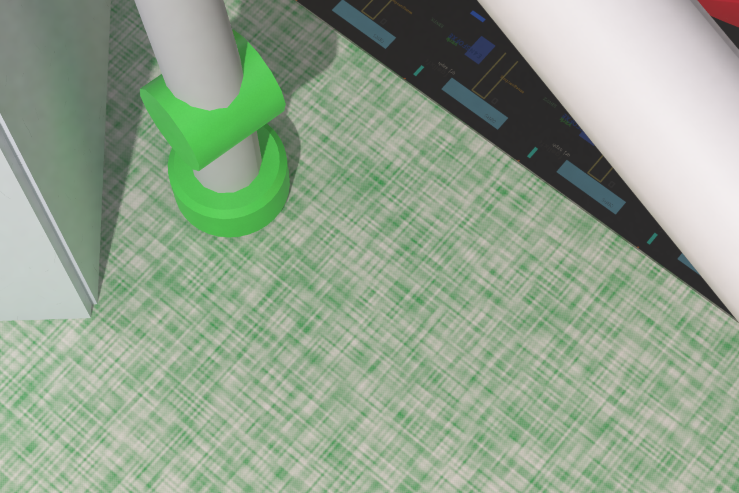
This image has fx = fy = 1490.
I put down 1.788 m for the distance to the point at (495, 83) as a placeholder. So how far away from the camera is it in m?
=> approx. 1.608 m
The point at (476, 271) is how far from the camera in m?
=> approx. 0.872 m
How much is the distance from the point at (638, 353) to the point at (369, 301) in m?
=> approx. 0.157 m
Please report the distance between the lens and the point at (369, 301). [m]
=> approx. 0.865 m
